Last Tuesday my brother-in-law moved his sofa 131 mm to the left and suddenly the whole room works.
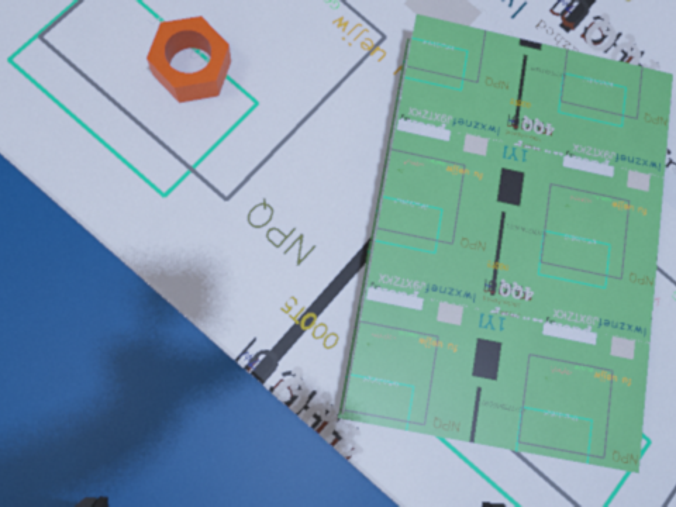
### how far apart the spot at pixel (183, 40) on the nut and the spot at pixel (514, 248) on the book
212 mm.

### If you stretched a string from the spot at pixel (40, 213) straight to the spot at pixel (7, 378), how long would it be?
260 mm.

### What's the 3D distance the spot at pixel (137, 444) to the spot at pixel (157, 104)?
807 mm.

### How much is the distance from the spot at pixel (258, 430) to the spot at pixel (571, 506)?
785 mm.

